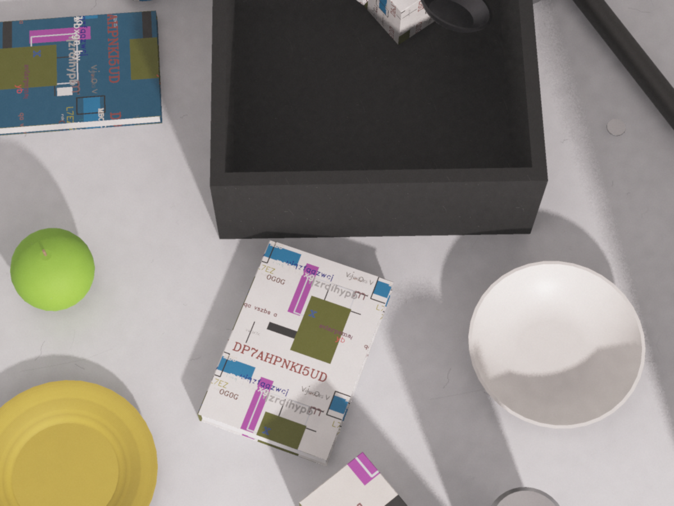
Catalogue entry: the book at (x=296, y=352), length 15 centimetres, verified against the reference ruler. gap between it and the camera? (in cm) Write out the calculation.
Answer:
Actual size: about 15.0 cm, as given
Opposite edges: (261, 442), (329, 260)
Apparent size = sqrt((329 - 261)^2 + (442 - 260)^2) = 194 px
Focal length: about 1420 px
Distance = focal length * actual size / apparent size = 1420 * 15.0 / 194 = 109.8 cm
